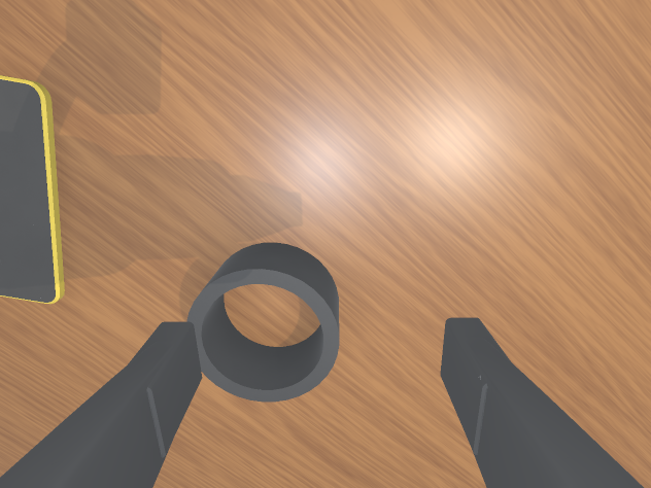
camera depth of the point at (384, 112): 229 mm
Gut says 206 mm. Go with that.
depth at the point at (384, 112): 229 mm
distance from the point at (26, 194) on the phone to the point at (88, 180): 40 mm
